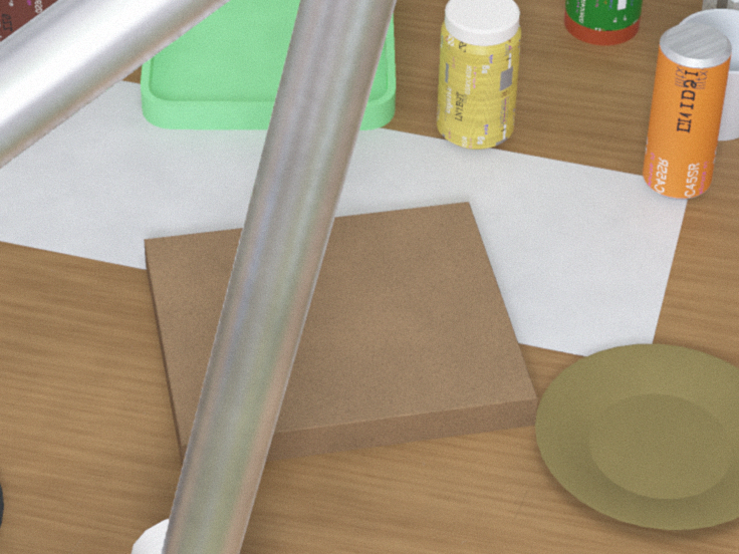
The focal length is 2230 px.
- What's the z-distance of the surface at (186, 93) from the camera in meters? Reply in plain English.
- The depth is 1.78m.
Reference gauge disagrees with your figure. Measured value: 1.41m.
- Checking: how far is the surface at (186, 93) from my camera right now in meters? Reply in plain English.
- Using the given value, 1.41m.
